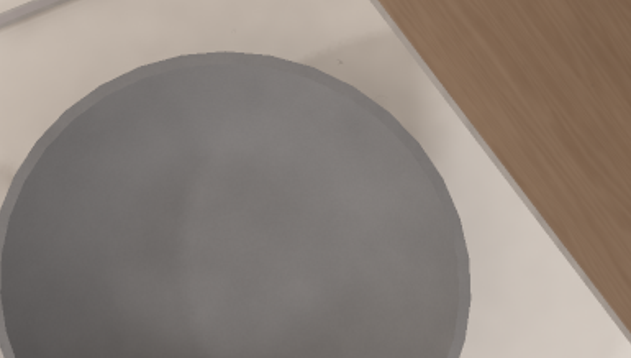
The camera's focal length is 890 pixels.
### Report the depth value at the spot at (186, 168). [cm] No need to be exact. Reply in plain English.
Close to 26 centimeters.

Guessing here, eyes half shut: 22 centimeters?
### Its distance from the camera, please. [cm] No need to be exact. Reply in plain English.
I'd say 26 centimeters.

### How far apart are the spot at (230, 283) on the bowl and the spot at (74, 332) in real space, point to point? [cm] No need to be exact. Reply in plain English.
Roughly 5 centimeters in a straight line.

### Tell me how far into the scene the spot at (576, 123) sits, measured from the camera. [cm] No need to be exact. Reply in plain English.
91 centimeters from the camera.

